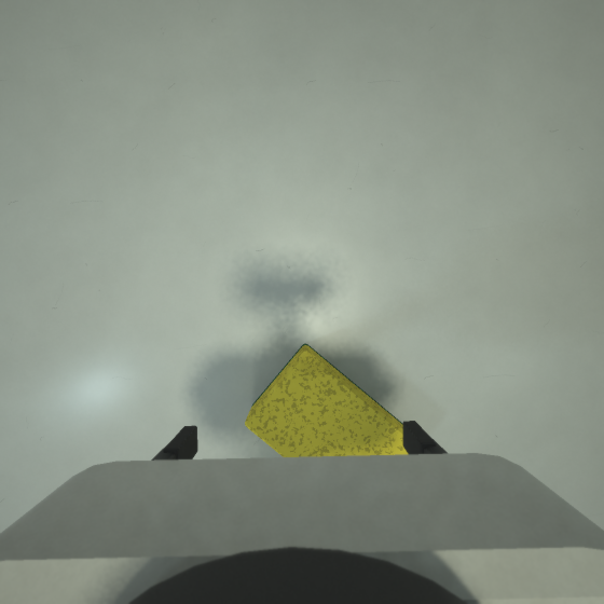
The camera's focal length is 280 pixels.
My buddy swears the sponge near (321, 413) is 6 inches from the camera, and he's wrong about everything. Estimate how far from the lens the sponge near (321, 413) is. 7 inches
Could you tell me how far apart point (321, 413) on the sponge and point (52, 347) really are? 8 inches
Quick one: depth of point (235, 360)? 8 inches
